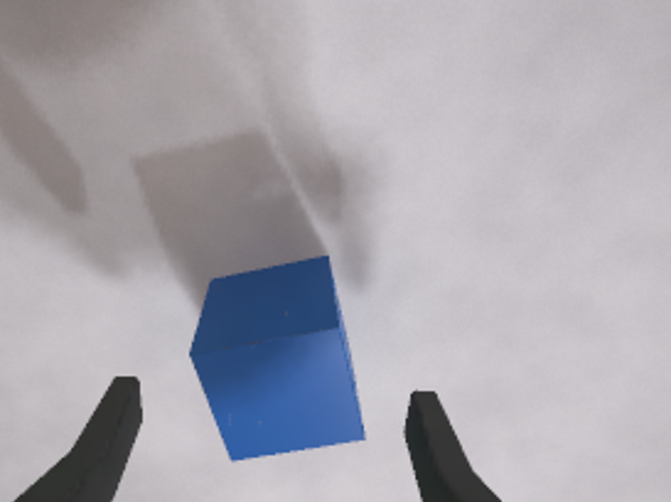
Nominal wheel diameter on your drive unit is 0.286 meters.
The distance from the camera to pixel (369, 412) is 0.203 meters.
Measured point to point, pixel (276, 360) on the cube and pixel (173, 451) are 0.101 meters apart.
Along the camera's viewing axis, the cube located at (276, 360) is 0.136 meters out.
